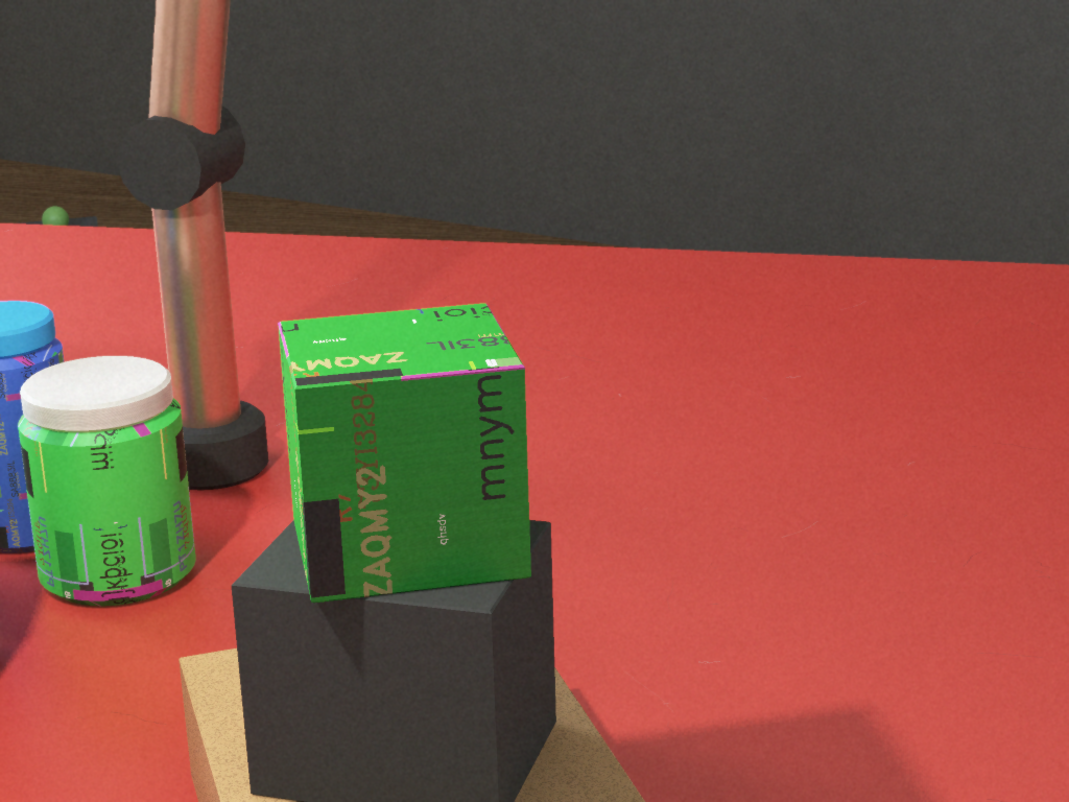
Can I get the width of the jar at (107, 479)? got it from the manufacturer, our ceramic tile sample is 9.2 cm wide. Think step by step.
Depth ≈ 98.0 cm
Opposite edges: (27, 491), (186, 470)
Size in pixels = √((186 - 27)² + (491 - 470)²) = 160 px
Focal length ≈ 1910 px
True size = depth × size in pixels / focal length = 98.0 × 160 / 1910 = 8.2 cm
